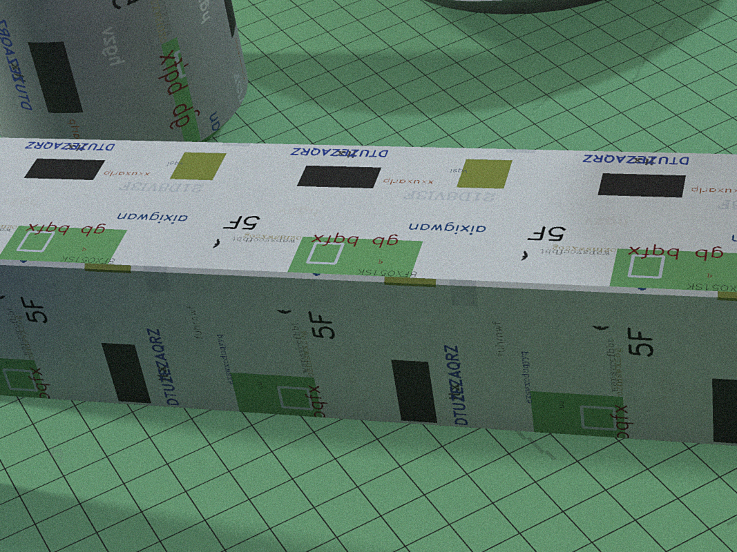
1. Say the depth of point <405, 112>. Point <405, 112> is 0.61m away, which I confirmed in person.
0.61m, as you mentioned.
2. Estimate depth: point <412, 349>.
The camera is 0.463m from point <412, 349>.
